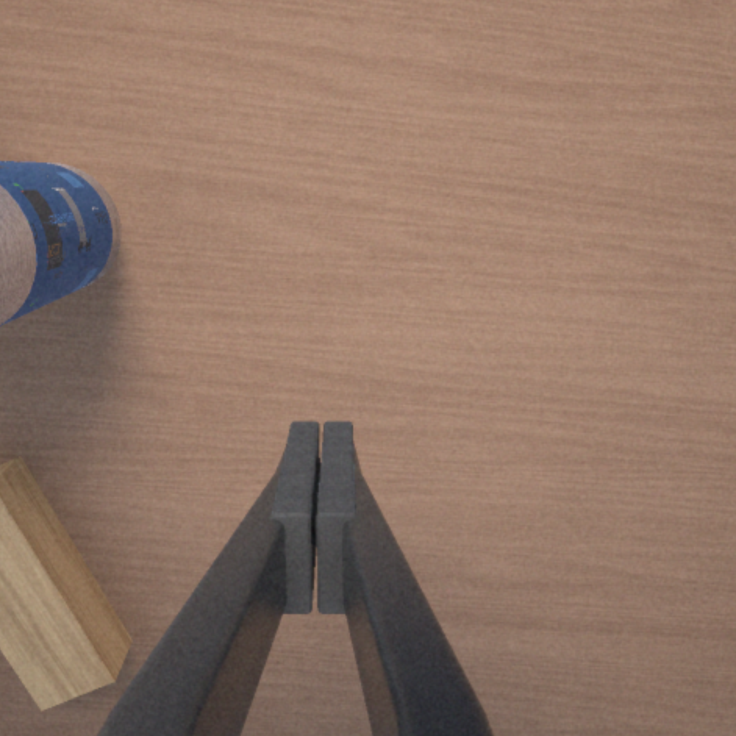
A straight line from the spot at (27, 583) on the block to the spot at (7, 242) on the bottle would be 20.8 centimetres long.
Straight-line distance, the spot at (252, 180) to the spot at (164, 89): 5.9 centimetres.
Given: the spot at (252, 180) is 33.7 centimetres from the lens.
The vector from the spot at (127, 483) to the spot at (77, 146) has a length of 17.9 centimetres.
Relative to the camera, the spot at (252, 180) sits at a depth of 33.7 centimetres.
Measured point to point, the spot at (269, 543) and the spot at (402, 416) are 27 centimetres apart.
